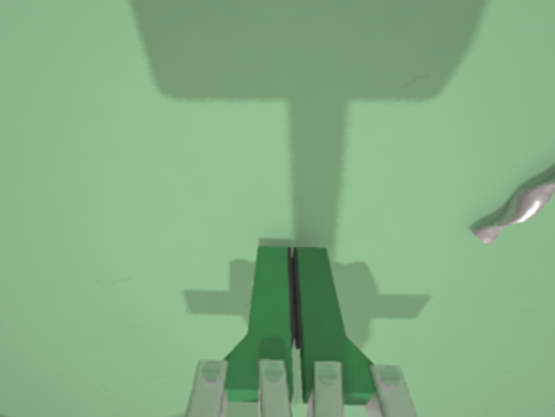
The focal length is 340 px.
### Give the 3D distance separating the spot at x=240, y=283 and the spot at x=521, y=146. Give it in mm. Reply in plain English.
104 millimetres or so.

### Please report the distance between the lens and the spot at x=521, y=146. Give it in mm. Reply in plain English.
It's roughly 92 millimetres from the lens.

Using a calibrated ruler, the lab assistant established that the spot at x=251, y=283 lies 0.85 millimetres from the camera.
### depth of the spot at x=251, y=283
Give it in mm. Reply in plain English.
It looks closer to 141 millimetres, so I'd double-check that 0.85 millimetres.

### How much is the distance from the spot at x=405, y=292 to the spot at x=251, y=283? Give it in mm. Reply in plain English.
65 millimetres

